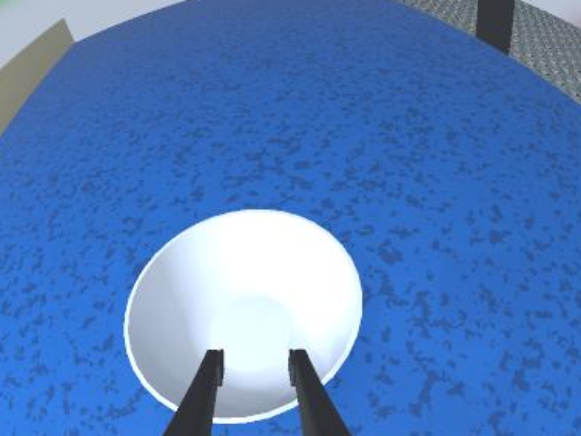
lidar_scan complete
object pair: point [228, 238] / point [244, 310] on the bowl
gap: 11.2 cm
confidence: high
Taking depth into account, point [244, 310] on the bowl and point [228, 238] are 11.2 cm apart.
